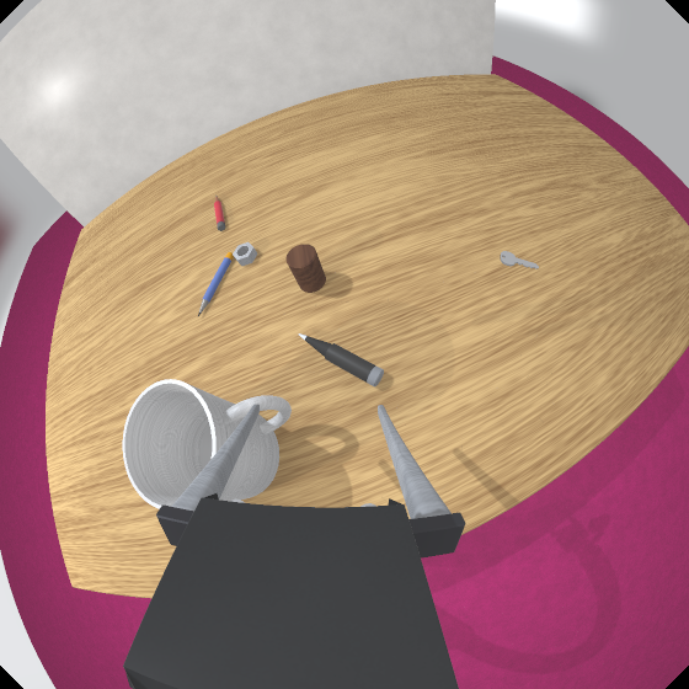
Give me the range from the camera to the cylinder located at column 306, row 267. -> Roughly 26.9 cm.
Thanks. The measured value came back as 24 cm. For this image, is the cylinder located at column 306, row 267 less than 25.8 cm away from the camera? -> yes
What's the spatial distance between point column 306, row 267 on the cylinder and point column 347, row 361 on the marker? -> 8.6 cm
